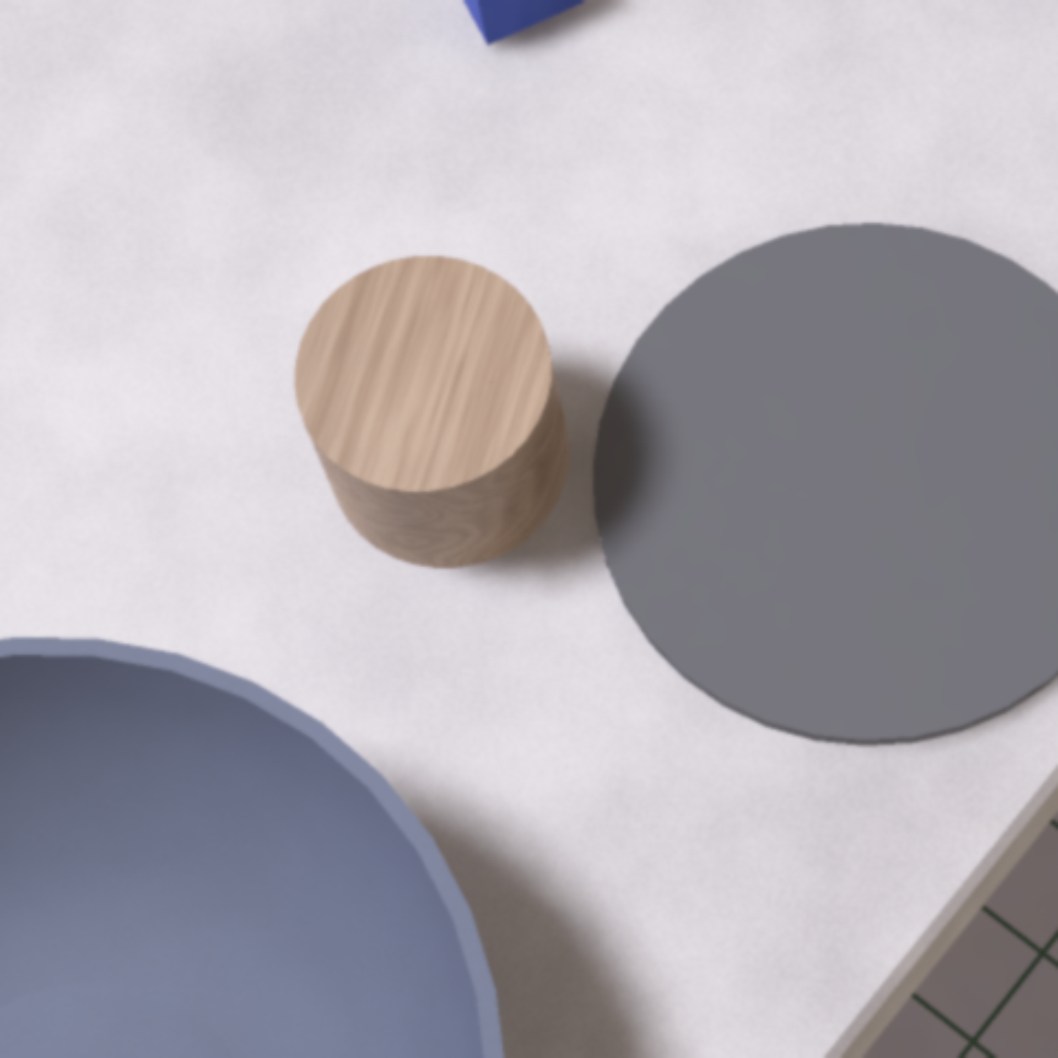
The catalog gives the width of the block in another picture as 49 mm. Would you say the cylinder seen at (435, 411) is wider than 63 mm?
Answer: no
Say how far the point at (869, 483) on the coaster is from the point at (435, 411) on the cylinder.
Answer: 81 mm
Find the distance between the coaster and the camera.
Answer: 562 mm
